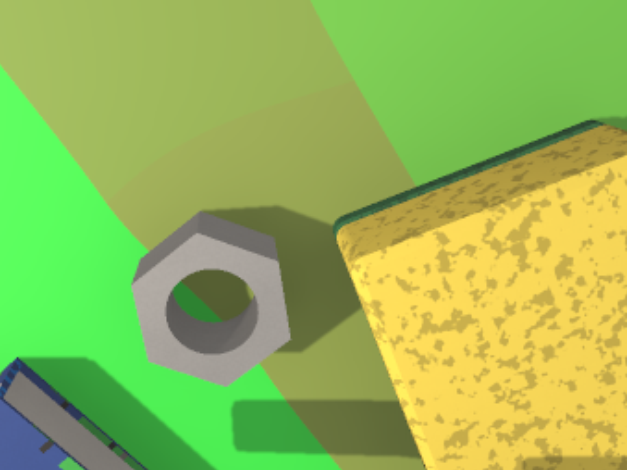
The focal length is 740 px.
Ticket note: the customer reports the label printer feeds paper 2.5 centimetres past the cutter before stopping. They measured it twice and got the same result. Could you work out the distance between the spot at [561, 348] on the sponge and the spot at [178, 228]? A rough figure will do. 9 centimetres
